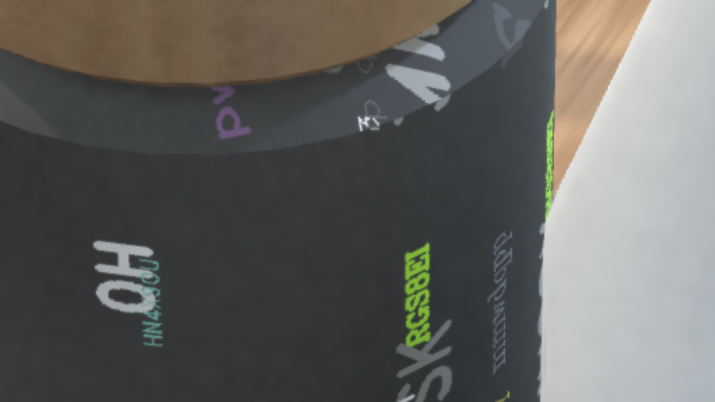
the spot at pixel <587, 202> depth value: 0.424 m
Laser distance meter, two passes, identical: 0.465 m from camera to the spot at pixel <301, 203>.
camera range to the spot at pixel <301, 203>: 0.465 m
